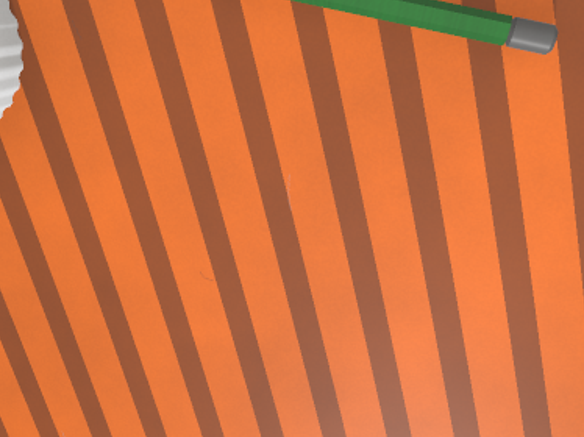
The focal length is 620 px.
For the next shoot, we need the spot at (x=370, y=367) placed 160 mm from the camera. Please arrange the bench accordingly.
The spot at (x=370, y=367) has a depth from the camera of 196 mm.
